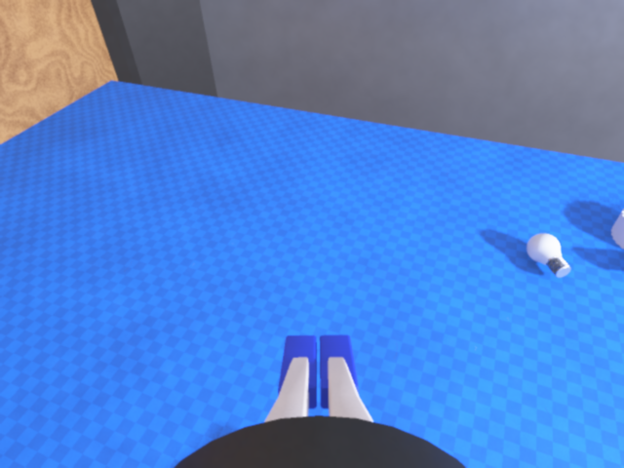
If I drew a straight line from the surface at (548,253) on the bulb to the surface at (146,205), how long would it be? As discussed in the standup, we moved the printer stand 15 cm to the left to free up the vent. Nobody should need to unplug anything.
Roughly 34.9 cm in a straight line.
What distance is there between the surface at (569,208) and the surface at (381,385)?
That's roughly 25.3 cm.
